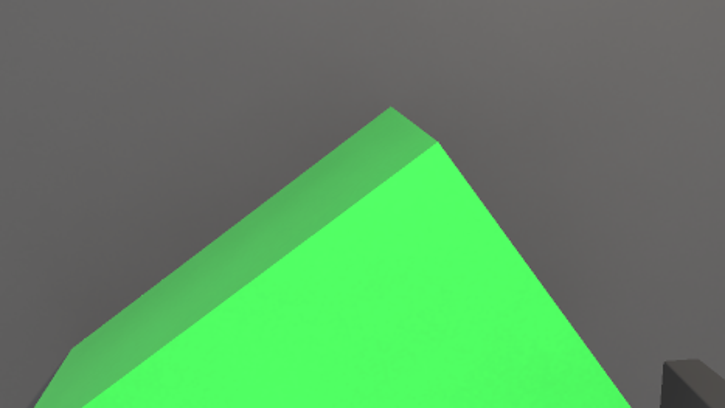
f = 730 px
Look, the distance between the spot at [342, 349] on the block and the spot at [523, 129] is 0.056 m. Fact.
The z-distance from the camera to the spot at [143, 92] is 0.119 m.
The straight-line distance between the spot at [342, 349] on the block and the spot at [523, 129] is 0.056 m.
